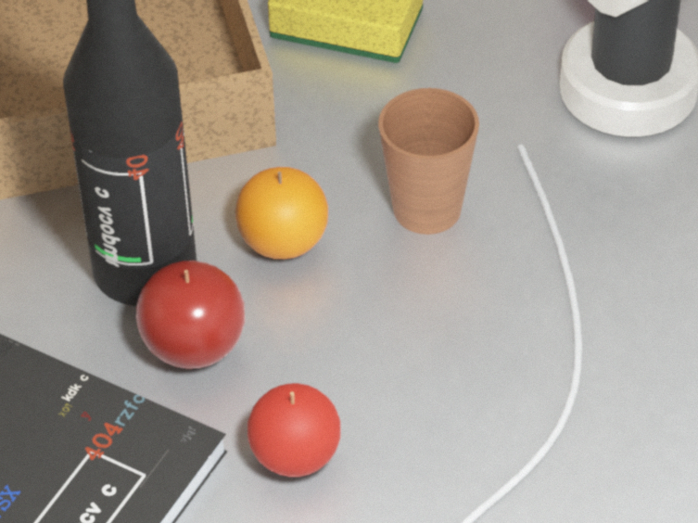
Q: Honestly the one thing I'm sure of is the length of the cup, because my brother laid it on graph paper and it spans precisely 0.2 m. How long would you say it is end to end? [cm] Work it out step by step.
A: True size = 20.0 cm (as stated)
So the length is 20.0 cm.
